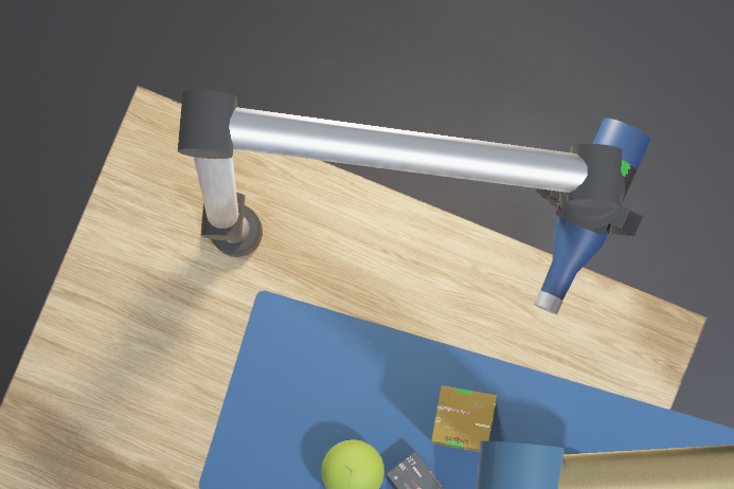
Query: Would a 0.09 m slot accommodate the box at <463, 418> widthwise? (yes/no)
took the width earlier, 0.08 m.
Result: Yes.
